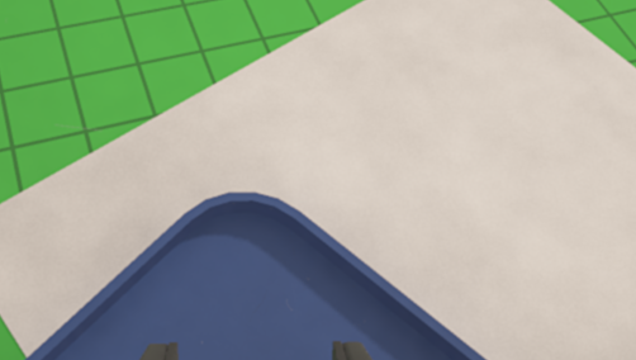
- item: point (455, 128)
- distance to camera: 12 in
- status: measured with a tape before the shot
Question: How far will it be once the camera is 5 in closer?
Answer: It works out to 7 in.

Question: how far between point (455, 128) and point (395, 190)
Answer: 1.8 in

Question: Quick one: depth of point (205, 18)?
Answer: Depth: 12.4 in.

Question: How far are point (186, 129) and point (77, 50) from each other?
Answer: 2.7 in

